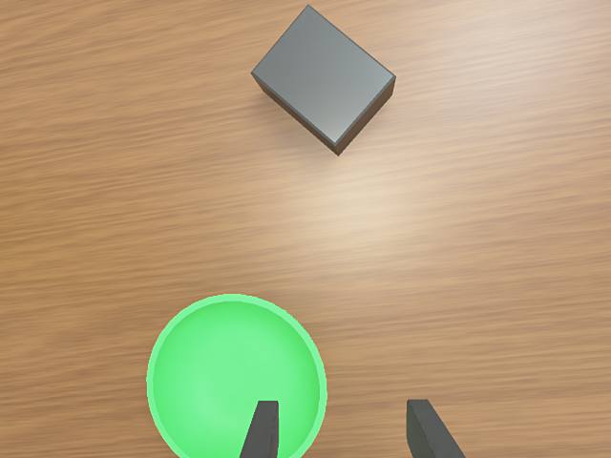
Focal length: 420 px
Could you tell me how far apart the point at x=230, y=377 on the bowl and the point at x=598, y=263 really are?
about 17.7 cm
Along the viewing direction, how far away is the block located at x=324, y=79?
about 17.7 cm
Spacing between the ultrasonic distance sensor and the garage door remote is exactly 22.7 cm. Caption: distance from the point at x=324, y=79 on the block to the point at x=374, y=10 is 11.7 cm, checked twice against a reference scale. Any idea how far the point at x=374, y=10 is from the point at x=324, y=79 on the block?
11.7 cm
